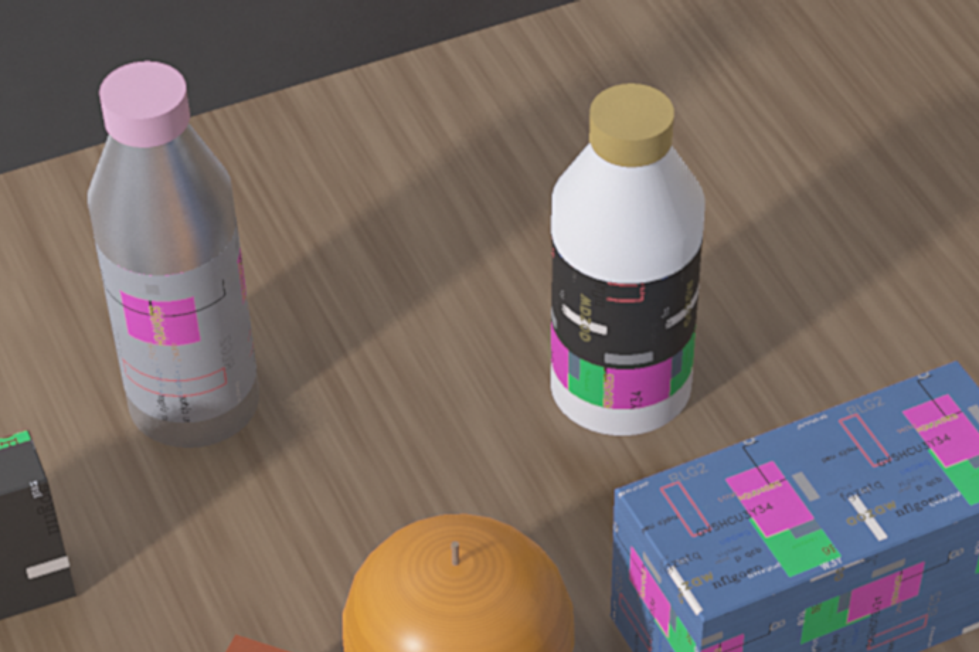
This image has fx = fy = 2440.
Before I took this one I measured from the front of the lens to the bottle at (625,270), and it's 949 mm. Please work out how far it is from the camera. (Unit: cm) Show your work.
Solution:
Depth ≈ 94.9 cm (as stated)
Answer: 94.9 cm
